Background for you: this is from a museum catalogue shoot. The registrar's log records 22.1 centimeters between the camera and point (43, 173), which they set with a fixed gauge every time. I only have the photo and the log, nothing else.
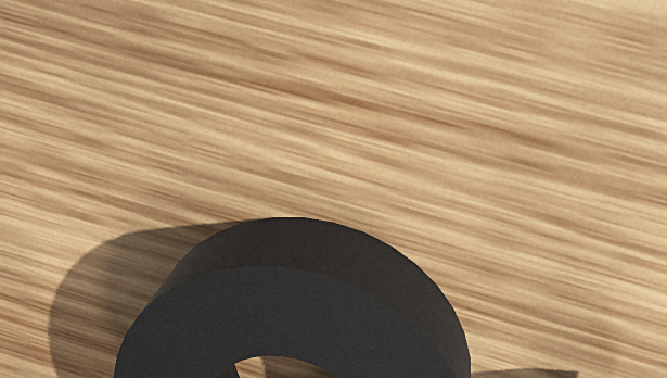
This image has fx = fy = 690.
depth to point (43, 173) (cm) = 22.1
